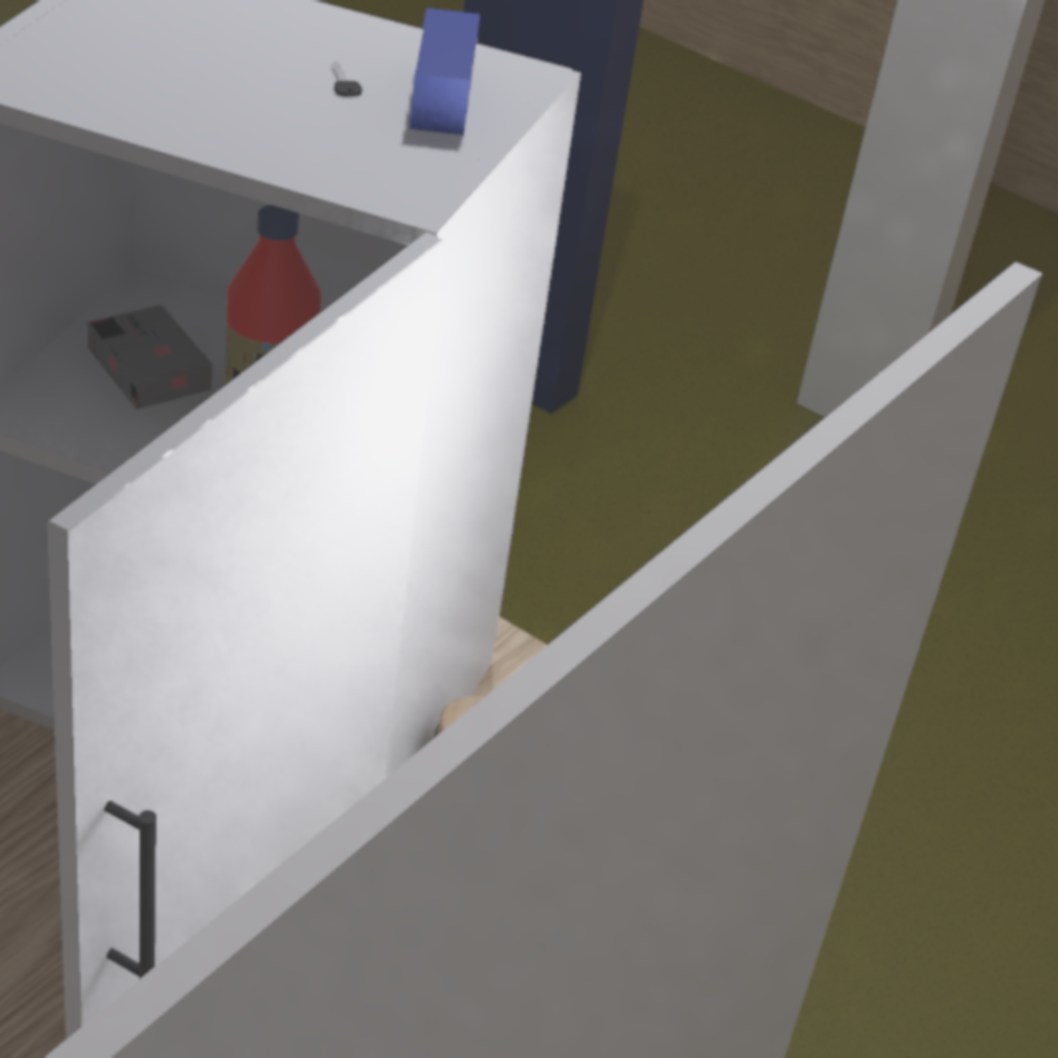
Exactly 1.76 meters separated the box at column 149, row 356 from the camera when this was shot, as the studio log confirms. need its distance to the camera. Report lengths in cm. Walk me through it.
Distance: about 176.0 cm (from the question)
No estimate is needed, so the answer is 176.0 cm.
